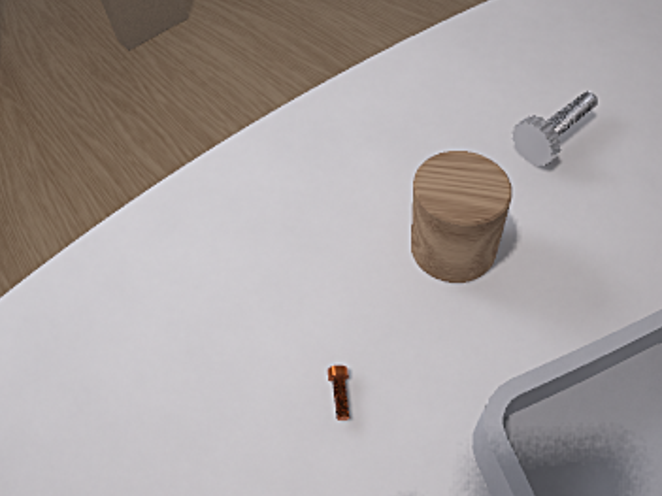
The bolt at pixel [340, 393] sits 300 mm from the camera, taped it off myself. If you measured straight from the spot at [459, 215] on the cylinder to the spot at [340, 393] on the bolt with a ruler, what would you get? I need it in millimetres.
118

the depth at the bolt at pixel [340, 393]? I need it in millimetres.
300

